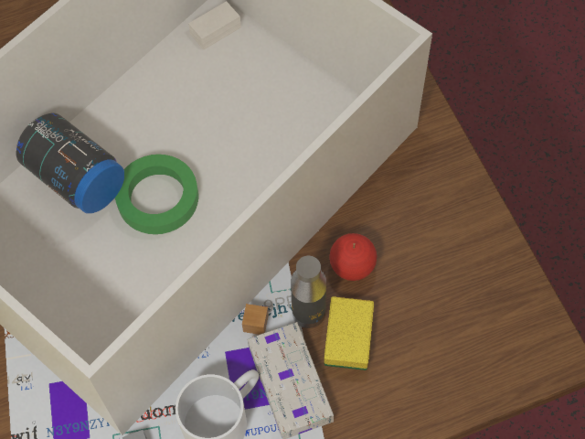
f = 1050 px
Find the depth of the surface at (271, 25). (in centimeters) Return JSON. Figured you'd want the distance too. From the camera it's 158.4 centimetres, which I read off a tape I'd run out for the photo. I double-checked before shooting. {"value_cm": 158.4}
